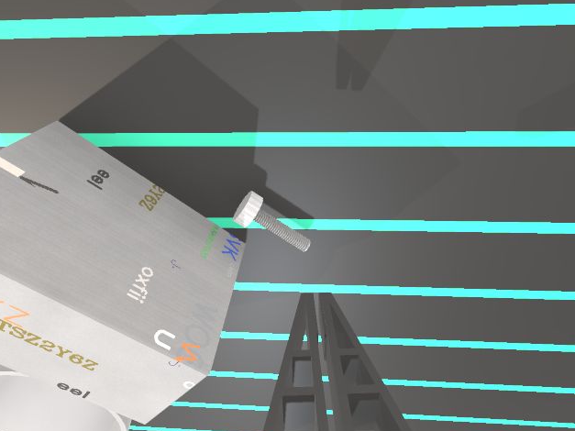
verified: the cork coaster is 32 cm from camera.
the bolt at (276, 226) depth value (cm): 19
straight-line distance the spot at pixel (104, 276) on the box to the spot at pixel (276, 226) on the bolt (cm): 9
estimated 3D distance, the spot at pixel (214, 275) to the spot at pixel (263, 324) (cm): 9
